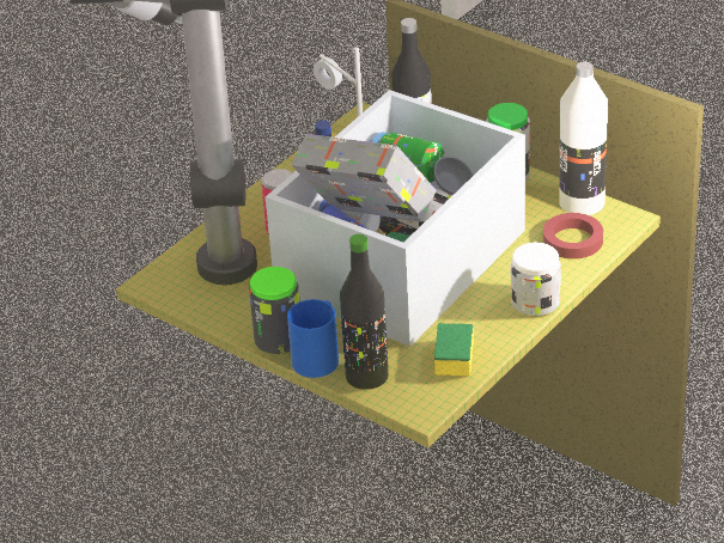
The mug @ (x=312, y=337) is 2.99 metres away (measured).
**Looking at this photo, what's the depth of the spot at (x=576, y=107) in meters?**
3.19 metres.

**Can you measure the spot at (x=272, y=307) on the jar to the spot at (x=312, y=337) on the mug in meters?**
0.08 metres.

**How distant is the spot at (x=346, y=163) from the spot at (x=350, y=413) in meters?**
1.1 metres.

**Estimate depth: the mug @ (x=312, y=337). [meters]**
2.99 metres.

